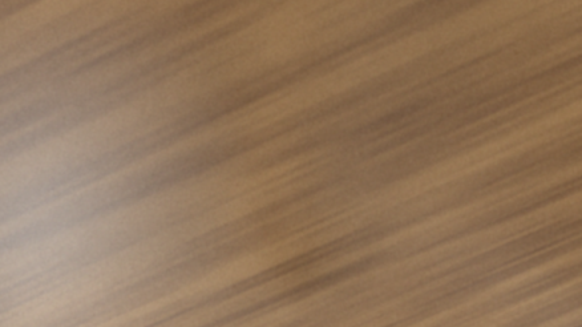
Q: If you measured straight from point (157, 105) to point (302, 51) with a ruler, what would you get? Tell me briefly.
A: About 19 millimetres.
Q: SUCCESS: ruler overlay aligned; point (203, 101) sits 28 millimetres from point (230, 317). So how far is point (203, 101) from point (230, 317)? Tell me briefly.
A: Using the given value, 28 millimetres.
